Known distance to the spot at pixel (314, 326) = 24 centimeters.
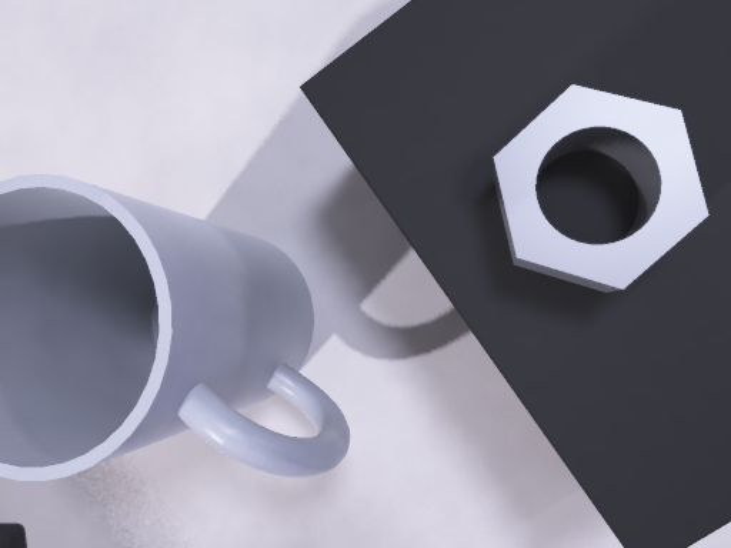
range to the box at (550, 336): 15 centimeters.
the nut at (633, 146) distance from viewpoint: 13 centimeters.
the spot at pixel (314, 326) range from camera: 24 centimeters.
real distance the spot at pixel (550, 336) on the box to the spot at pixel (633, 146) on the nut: 5 centimeters.
